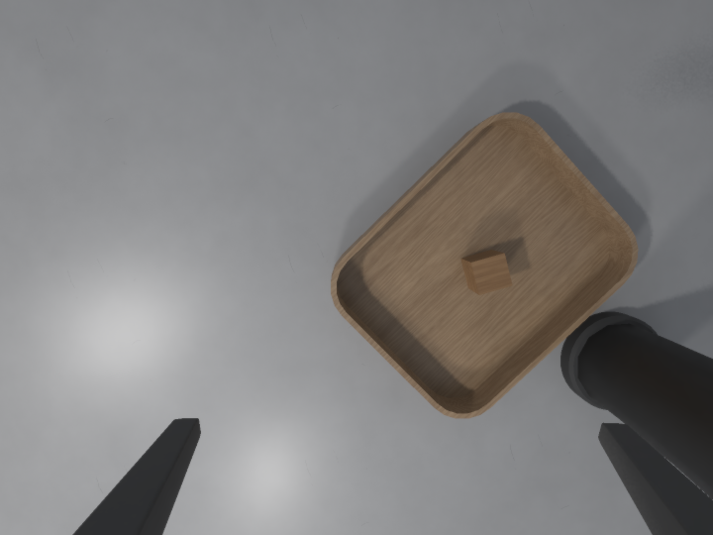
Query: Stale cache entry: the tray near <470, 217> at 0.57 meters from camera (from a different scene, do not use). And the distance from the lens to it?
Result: The distance between the lens and the tray near <470, 217> is 0.436 meters.
